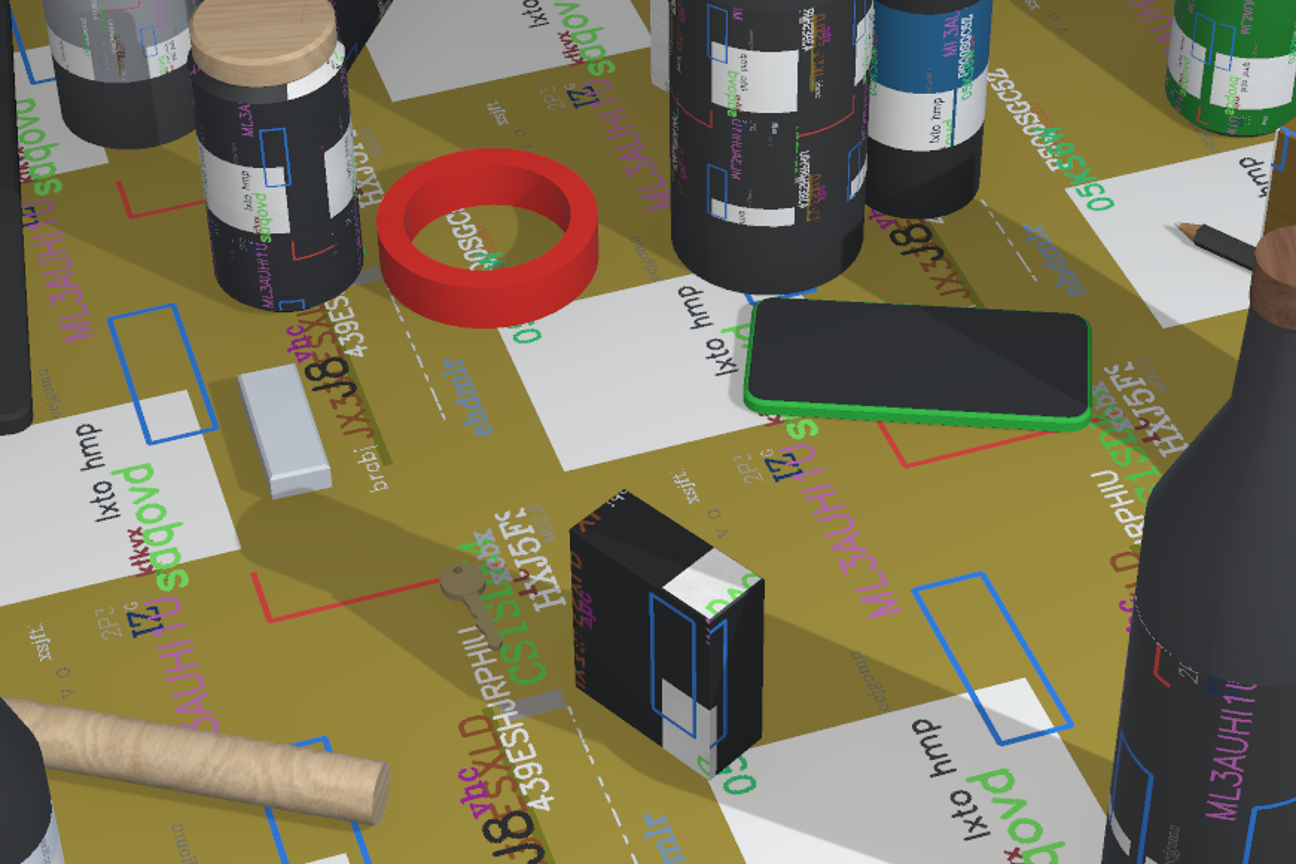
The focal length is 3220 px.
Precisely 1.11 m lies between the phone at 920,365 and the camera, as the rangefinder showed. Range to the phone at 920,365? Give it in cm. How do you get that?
Distance = 111.0 cm, as given
Answer: 111.0 cm
